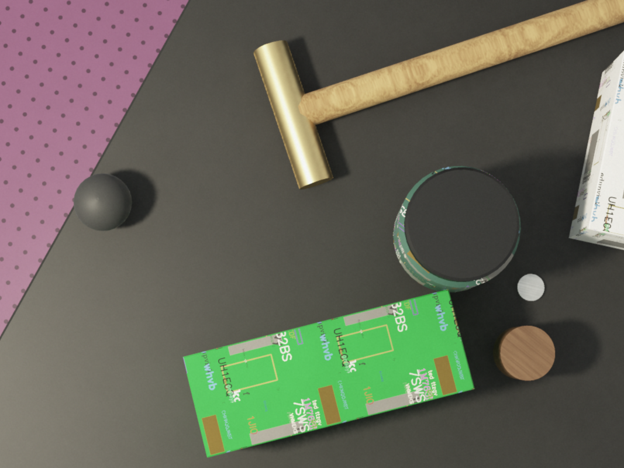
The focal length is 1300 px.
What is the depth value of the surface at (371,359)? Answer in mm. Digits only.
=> 907
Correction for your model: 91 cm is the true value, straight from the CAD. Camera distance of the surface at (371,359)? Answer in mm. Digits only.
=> 910
